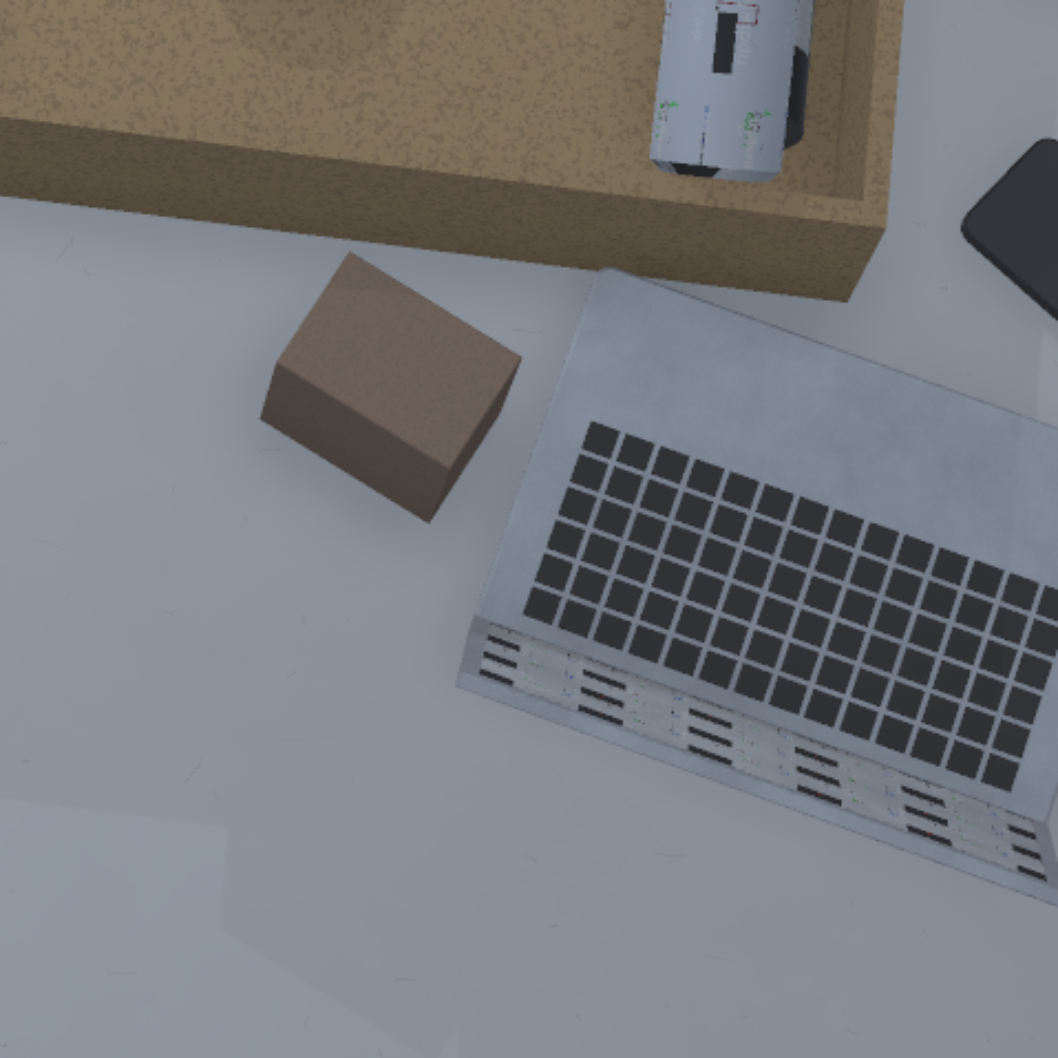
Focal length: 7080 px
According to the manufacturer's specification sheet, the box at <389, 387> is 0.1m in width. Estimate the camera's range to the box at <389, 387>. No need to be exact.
Approx. 3.3m.

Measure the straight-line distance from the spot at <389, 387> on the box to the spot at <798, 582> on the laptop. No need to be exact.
Approx. 0.2m.

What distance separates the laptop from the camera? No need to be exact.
Approx. 3.4m.

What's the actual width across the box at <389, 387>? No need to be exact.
0.1m.

